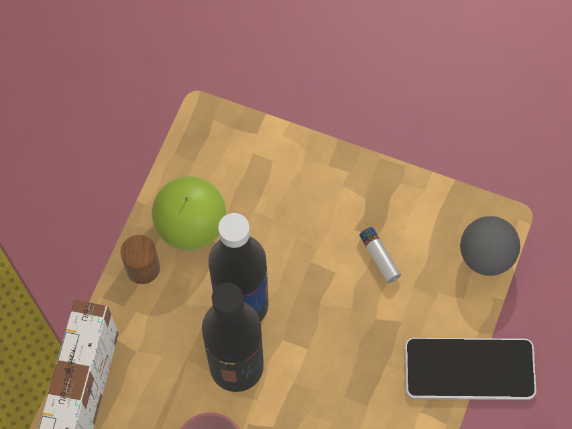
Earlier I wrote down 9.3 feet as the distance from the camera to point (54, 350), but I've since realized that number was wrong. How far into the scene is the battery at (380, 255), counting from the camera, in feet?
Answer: 5.2 feet
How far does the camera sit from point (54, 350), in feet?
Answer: 8.2 feet
